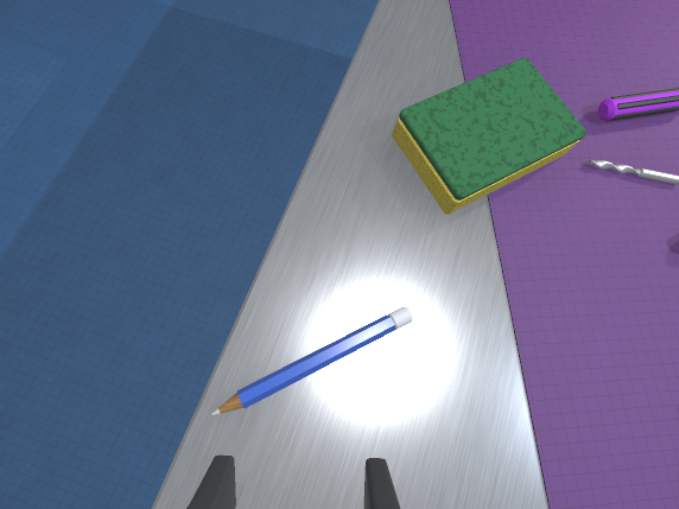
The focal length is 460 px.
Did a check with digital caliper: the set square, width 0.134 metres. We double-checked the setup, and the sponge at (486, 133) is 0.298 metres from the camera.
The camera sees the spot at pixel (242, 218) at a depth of 1.005 metres.
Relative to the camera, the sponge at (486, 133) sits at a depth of 0.298 metres.
